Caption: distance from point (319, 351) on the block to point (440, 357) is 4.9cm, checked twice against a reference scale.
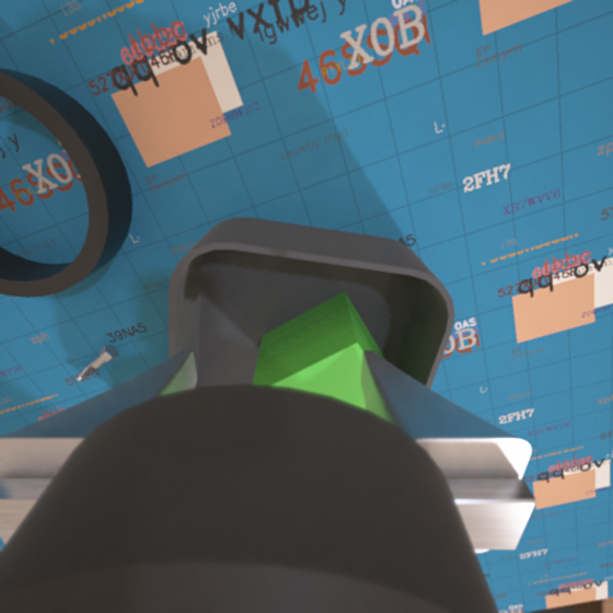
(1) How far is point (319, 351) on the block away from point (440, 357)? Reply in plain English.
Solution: I get 4.9cm.
